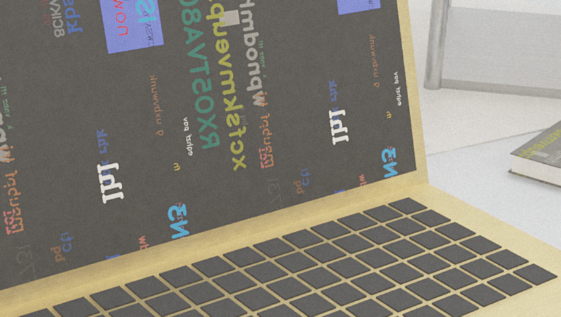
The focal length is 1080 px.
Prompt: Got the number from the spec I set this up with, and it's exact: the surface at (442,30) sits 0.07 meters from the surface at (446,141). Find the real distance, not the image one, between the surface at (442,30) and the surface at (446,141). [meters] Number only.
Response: 0.07

